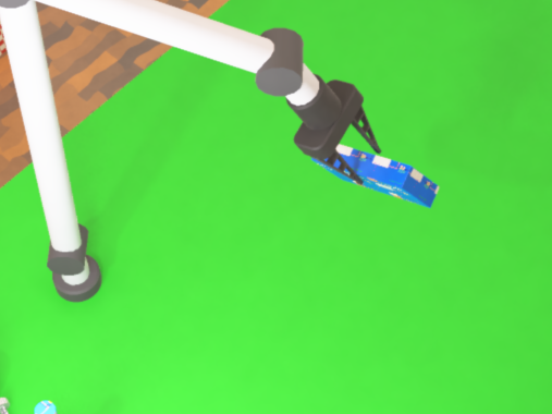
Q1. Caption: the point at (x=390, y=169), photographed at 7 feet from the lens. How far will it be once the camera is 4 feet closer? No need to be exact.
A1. 3 feet

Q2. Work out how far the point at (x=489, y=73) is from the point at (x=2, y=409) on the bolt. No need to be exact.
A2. ~4 feet

